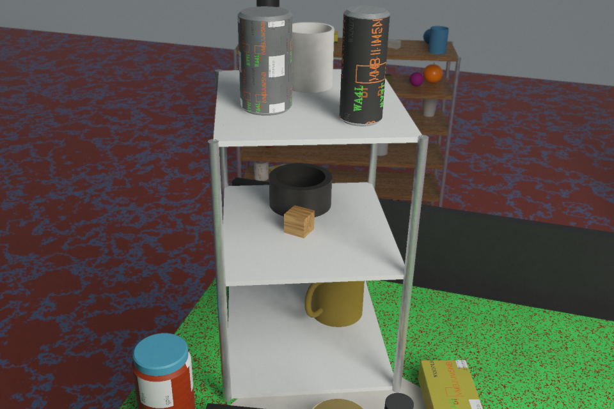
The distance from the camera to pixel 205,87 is 179.9 in.
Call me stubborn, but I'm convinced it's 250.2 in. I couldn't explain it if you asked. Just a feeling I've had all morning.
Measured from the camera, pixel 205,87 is 179.9 in away.
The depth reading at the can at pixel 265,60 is 31.3 in.
